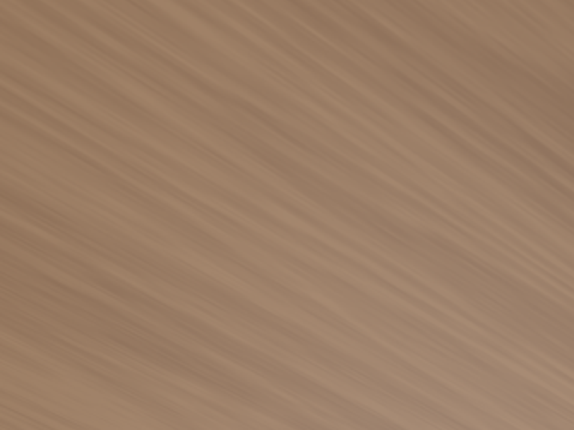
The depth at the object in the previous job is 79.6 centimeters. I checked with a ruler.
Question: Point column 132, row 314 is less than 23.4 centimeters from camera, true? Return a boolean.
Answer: true

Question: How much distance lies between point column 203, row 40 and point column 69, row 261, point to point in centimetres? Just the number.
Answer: 5.3

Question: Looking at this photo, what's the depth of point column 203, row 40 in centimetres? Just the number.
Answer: 14.6

